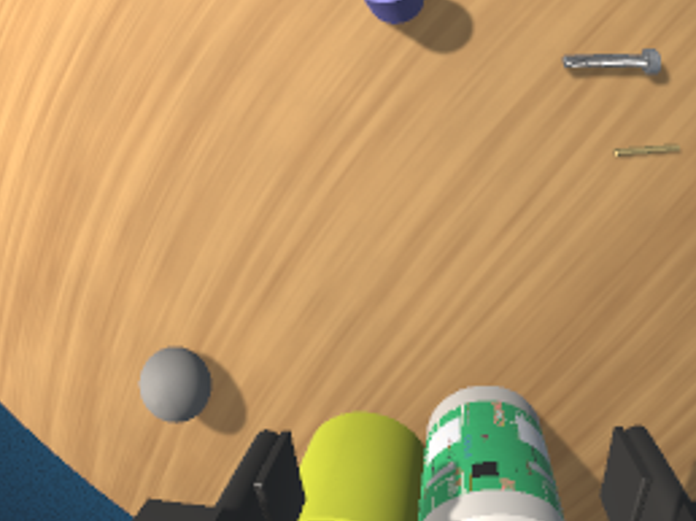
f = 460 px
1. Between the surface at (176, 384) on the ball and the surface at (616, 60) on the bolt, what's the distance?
~0.246 metres
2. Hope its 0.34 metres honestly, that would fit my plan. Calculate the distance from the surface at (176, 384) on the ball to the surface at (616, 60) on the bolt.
~0.246 metres
